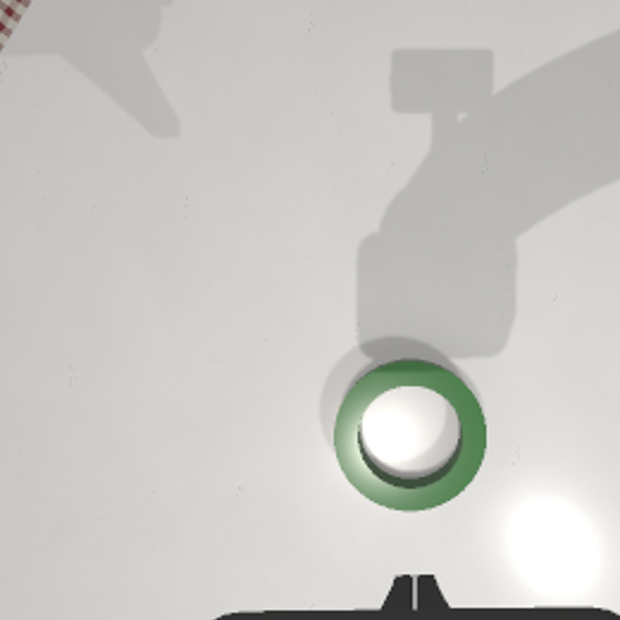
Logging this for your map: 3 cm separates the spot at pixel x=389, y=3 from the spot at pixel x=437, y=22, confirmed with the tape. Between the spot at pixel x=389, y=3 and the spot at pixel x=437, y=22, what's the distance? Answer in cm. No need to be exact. 3 cm
